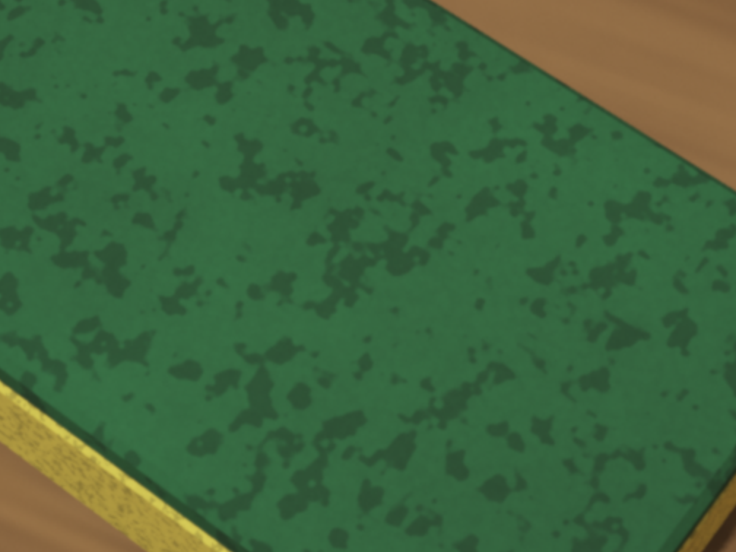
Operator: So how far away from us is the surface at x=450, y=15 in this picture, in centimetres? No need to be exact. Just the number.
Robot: 23
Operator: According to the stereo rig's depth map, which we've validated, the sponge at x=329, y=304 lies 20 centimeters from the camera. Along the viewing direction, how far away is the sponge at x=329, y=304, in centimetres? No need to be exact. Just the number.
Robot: 20
